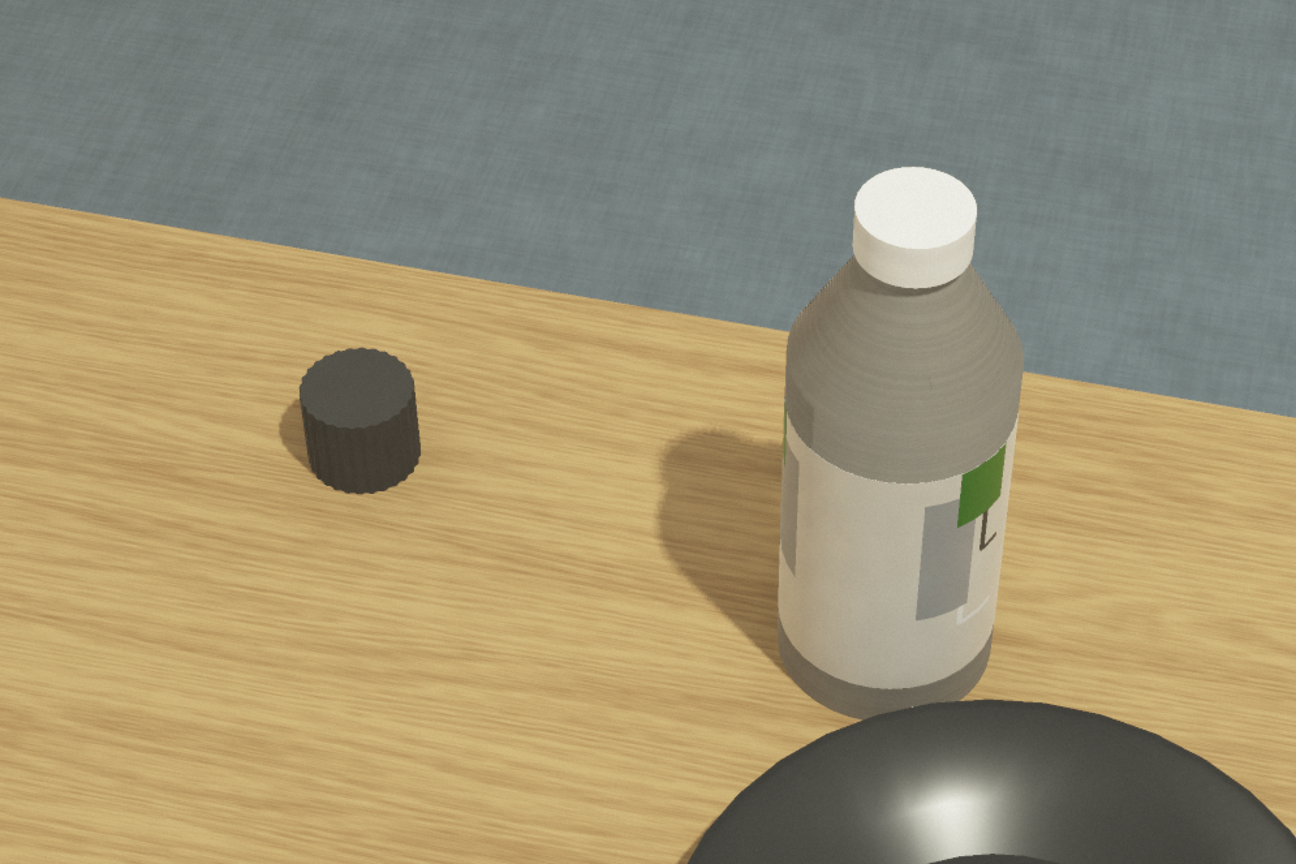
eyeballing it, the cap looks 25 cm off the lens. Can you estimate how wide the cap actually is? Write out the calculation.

Depth ≈ 85.8 cm
Edges: (304, 426), (418, 415)
Span in the image = √((418 - 304)² + (426 - 415)²) = 115 px
Focal length ≈ 2930 px
Actual span = depth × span in the image / focal length = 85.8 × 115 / 2930 = 3.4 cm
